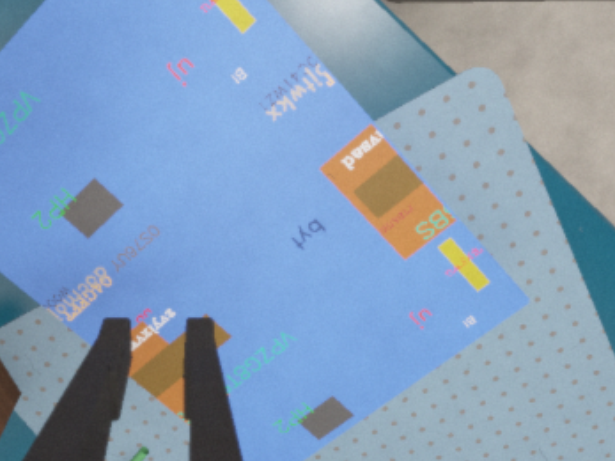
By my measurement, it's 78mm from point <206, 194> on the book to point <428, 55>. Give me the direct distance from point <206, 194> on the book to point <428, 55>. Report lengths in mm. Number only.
78
